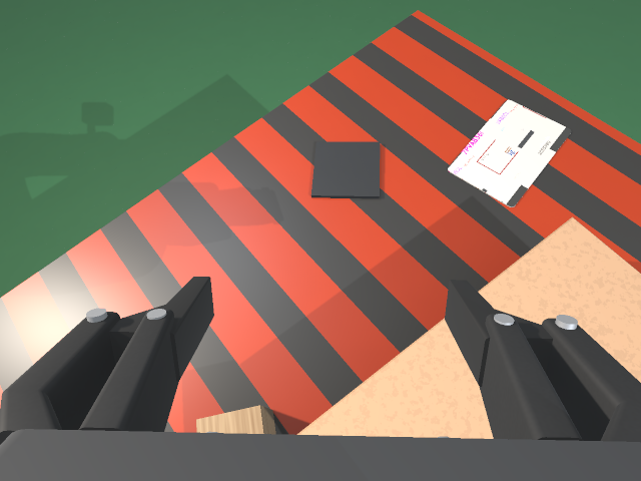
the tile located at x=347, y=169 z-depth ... 0.308 m
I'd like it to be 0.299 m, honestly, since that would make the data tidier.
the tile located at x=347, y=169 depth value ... 0.308 m
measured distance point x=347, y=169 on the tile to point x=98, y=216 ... 1.108 m
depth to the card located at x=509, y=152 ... 0.305 m
